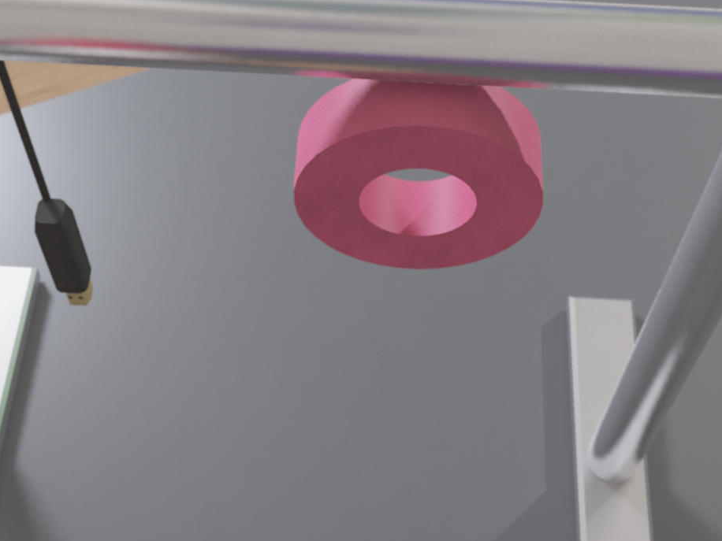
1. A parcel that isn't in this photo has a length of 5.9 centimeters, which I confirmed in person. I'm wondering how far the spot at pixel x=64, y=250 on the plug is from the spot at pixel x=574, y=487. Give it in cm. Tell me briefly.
It comes to 25.4 centimeters.
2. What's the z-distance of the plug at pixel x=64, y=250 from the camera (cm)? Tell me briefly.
Maybe 37.4 centimeters.
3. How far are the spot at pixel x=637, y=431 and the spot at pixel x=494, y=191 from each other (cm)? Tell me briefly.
I'd say 18 centimeters.
